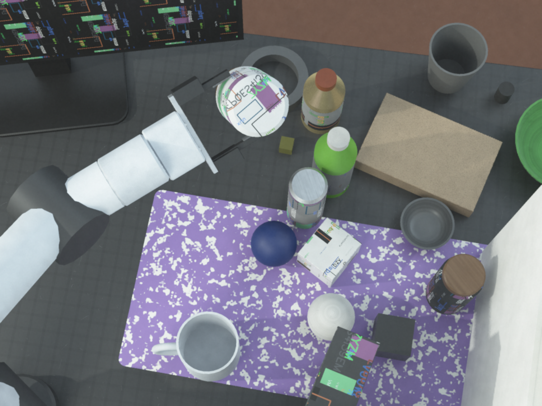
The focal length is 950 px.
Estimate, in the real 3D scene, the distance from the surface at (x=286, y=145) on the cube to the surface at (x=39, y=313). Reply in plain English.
A string stretched from the surface at (x=286, y=145) on the cube to the surface at (x=39, y=313) would measure 0.44 m.
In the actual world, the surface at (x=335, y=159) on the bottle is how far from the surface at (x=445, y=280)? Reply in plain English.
In the real scene, the surface at (x=335, y=159) on the bottle and the surface at (x=445, y=280) are separated by 0.22 m, point to point.
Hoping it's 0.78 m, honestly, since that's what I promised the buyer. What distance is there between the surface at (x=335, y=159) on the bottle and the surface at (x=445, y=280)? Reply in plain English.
The direct distance between the surface at (x=335, y=159) on the bottle and the surface at (x=445, y=280) works out to 0.22 m.
